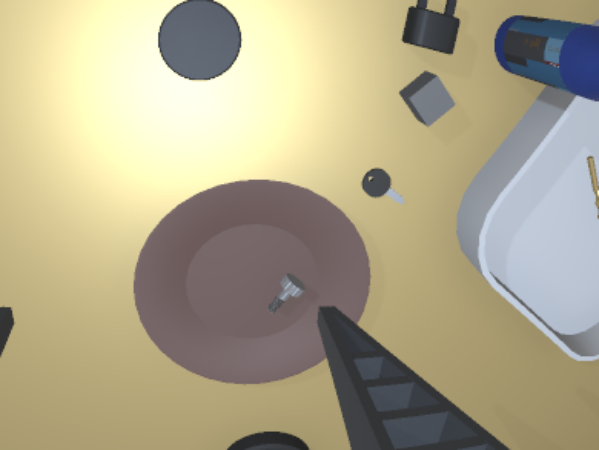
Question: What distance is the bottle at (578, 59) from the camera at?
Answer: 0.294 meters

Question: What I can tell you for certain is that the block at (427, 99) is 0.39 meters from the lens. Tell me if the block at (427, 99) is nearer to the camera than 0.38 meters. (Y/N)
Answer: N

